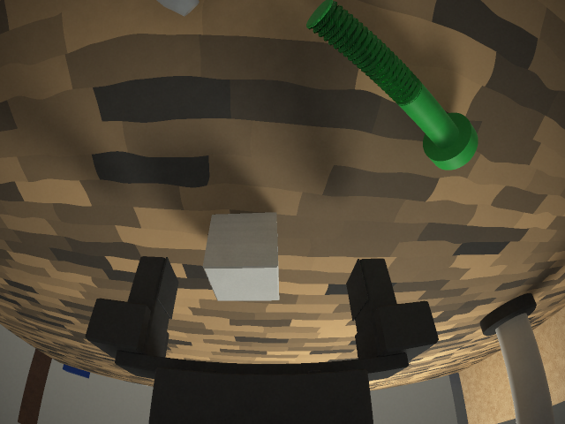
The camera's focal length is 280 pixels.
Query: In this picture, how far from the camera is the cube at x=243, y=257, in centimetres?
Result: 11.6 centimetres
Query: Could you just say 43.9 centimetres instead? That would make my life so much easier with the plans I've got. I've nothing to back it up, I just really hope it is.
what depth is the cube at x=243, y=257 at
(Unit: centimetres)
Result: 11.6 centimetres
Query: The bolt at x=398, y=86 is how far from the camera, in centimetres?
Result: 7.6 centimetres
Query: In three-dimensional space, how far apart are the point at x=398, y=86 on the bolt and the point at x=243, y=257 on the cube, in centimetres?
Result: 8.8 centimetres
